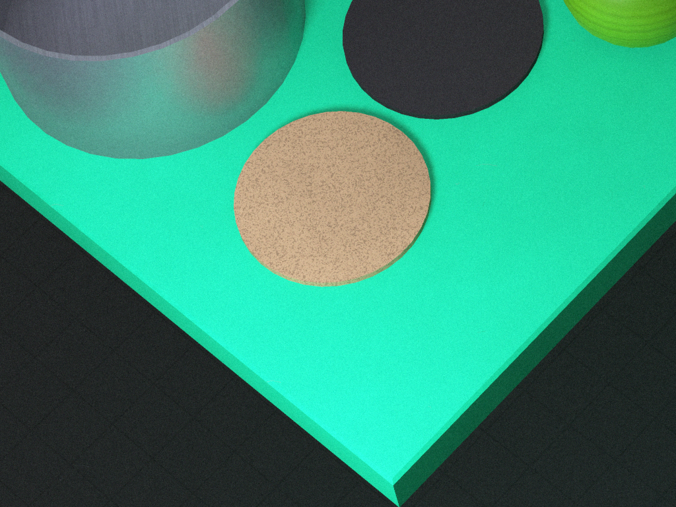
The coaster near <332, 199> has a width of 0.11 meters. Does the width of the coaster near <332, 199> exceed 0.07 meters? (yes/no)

yes

